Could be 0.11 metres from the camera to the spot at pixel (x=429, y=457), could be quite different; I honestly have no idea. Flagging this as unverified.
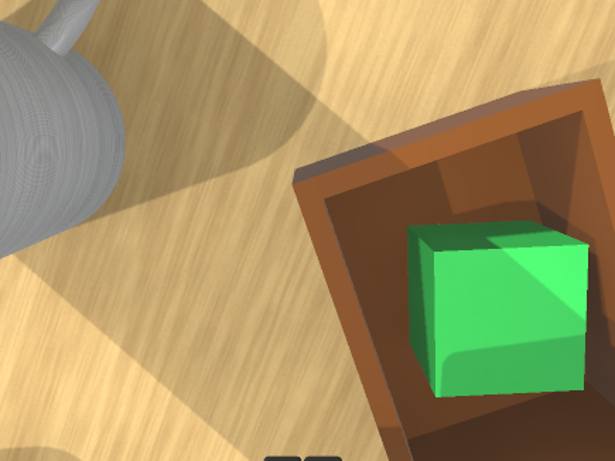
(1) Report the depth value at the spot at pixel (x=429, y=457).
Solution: Approx. 0.203 metres.
